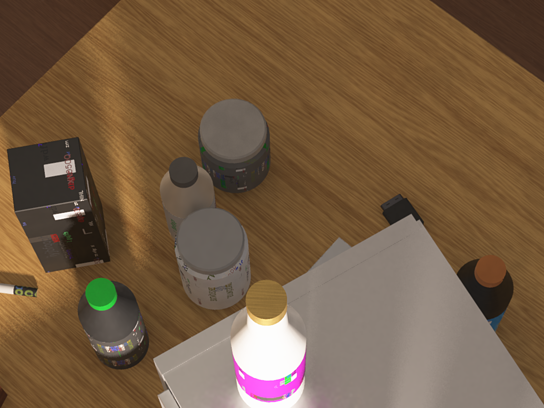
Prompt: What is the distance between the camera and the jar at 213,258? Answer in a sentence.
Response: The jar at 213,258 sits about 141.5 cm away.

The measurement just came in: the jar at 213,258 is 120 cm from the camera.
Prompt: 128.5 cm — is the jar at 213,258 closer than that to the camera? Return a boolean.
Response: True

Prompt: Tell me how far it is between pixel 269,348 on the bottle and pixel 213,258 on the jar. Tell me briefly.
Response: Straight line: 33 cm.

